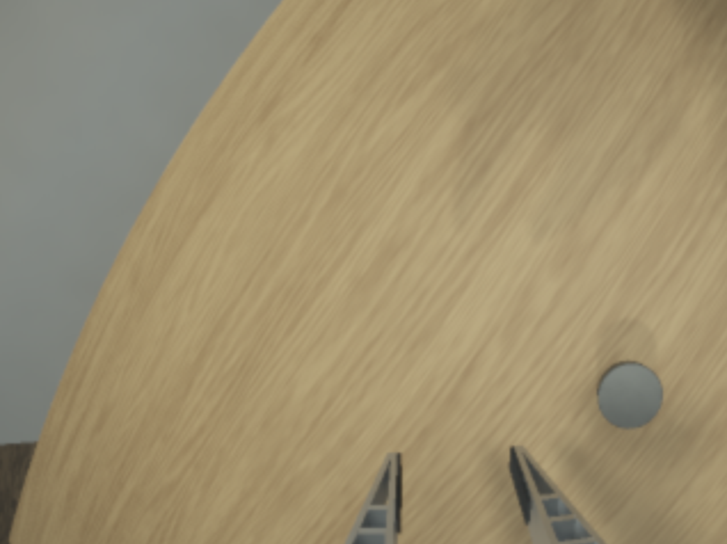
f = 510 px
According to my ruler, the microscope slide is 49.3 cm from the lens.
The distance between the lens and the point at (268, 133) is 34 cm.
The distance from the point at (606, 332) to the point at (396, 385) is 11.6 cm.
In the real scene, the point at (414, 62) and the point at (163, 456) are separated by 32.8 cm, point to point.
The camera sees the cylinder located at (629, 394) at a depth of 20.1 cm.
